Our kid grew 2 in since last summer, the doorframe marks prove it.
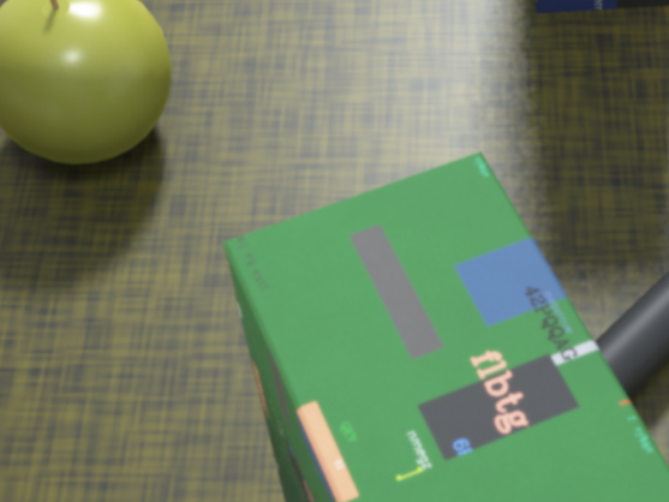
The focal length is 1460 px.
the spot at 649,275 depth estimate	23 in.
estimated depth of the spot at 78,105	23 in.
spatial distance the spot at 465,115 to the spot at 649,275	5 in.
